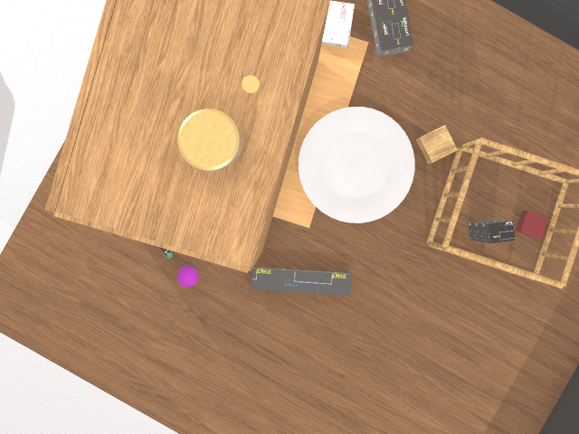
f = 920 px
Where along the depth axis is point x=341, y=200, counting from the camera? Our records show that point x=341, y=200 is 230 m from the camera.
230 m can't be right. It looks like about 1.85 m.
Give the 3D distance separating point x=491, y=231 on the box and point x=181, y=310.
~0.64 m
